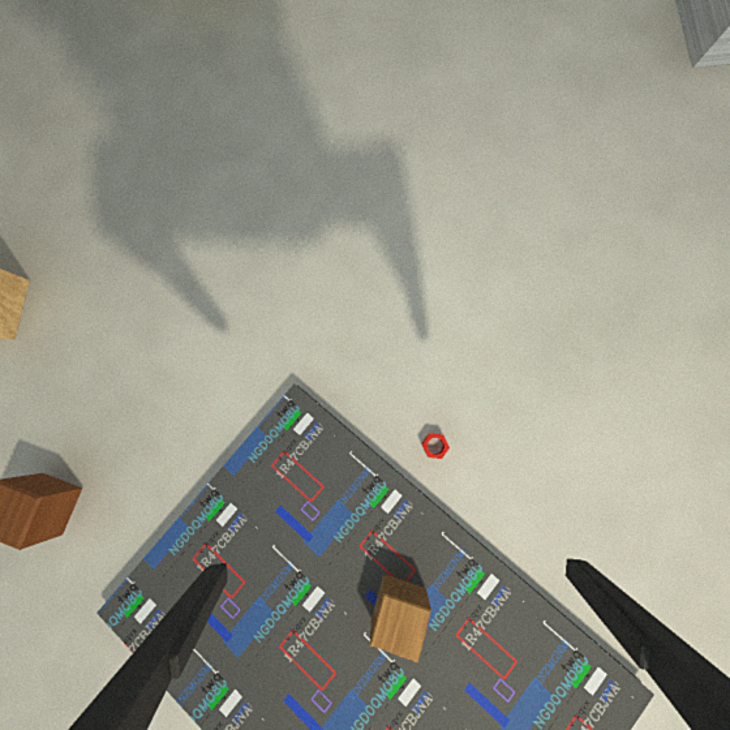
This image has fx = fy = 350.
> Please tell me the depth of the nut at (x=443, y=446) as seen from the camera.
The nut at (x=443, y=446) is at a depth of 19.2 cm.
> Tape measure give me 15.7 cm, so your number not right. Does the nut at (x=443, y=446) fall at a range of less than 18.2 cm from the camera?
yes
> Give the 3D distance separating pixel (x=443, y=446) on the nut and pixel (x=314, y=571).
Measured point to point, pixel (x=443, y=446) on the nut and pixel (x=314, y=571) are 7.6 cm apart.
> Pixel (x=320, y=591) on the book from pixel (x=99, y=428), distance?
In the real scene, pixel (x=320, y=591) on the book and pixel (x=99, y=428) are separated by 12.9 cm, point to point.
